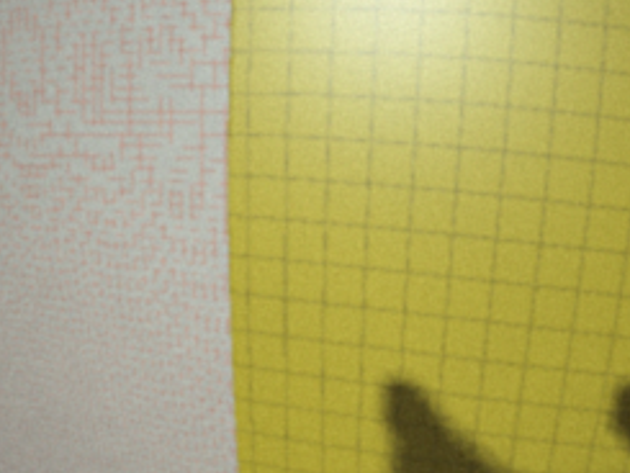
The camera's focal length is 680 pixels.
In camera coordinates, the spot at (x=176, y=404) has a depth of 104cm.
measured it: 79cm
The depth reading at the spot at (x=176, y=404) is 79cm.
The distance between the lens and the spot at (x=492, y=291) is 17cm.
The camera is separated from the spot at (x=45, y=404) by 86cm.
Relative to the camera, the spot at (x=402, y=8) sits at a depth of 16cm.
